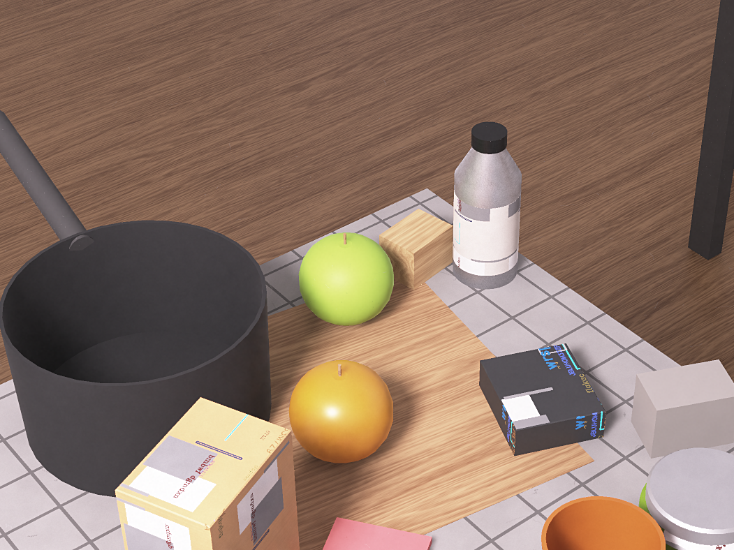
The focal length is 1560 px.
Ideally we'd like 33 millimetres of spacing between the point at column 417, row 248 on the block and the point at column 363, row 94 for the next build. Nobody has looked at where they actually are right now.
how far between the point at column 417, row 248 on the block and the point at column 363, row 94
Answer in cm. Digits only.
179
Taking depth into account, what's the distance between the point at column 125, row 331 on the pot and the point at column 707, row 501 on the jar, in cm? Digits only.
52.8
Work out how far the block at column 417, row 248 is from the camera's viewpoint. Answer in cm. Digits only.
134.5
